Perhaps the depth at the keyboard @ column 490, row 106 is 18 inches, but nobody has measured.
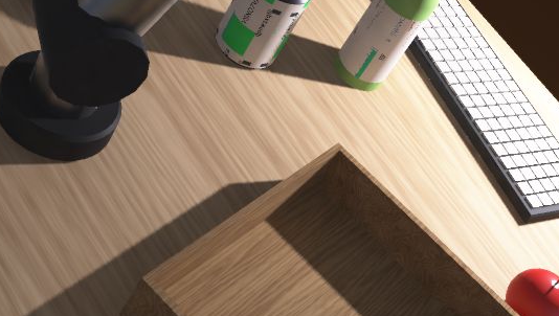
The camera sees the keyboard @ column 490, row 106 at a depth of 53.9 inches.
